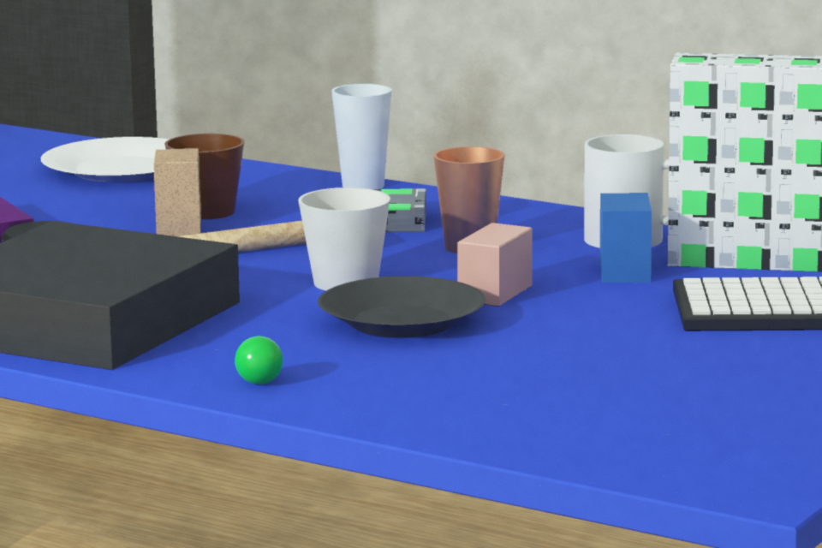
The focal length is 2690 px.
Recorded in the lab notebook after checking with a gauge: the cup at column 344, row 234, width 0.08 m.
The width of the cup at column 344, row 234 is 0.08 m.
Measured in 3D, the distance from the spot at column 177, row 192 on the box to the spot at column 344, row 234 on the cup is 0.28 m.
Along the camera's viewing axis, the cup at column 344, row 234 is 2.68 m out.
